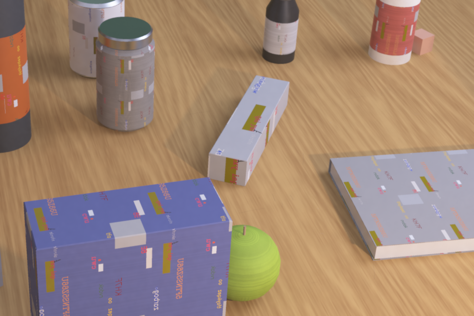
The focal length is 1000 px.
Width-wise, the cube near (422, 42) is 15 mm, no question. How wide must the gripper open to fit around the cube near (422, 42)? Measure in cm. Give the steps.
True span = 1.5 cm (as stated)
There's nothing to calculate: the width is 1.5 cm.
